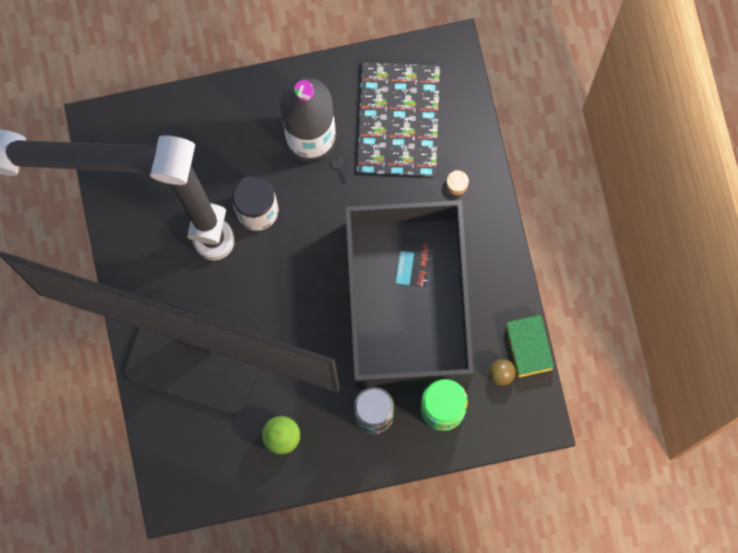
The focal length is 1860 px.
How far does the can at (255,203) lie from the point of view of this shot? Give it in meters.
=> 3.2
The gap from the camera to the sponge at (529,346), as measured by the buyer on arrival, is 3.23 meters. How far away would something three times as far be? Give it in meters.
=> 9.69
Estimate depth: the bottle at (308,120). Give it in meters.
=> 3.08
